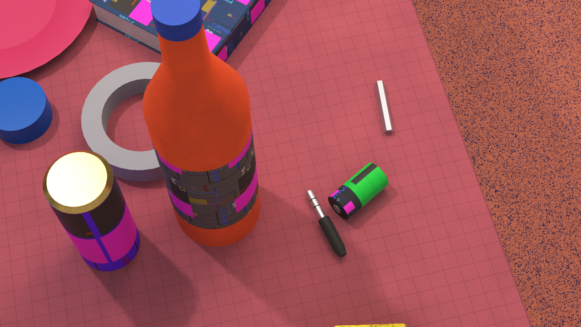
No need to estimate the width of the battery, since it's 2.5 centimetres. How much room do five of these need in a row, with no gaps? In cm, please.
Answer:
12.5
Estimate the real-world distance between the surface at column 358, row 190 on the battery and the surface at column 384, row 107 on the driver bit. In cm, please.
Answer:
9.8
